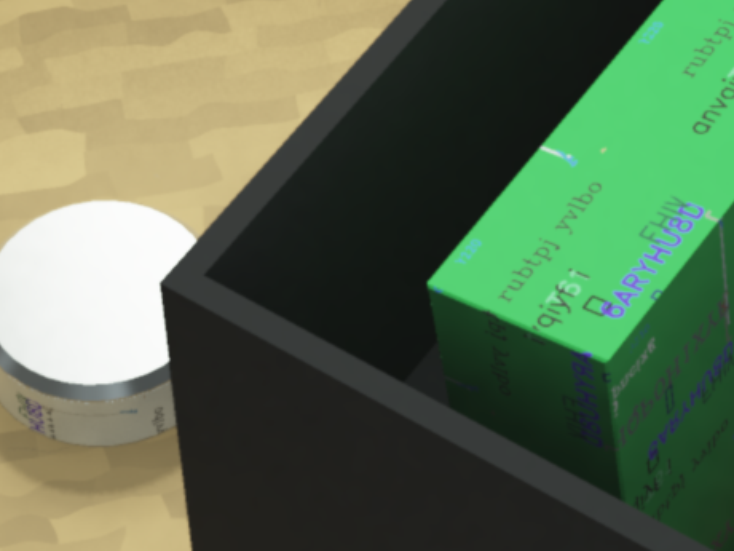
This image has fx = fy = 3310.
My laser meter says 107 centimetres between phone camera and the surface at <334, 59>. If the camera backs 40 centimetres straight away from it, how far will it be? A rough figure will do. That comes to 147 centimetres.
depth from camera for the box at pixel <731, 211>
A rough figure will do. 84 centimetres.
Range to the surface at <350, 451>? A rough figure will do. 83 centimetres from the camera.
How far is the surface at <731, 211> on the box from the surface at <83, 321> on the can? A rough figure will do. It comes to 22 centimetres.
